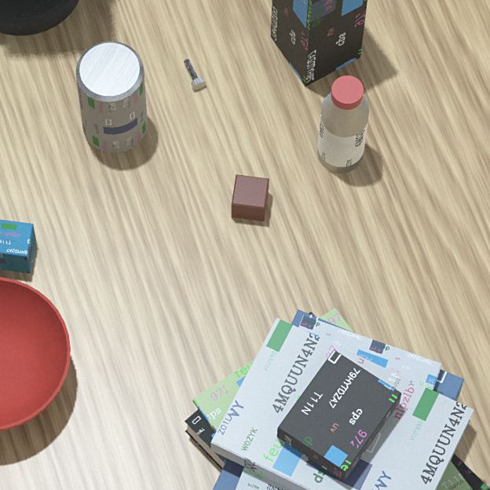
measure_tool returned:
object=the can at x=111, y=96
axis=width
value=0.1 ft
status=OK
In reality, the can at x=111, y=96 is 0.1 ft wide.
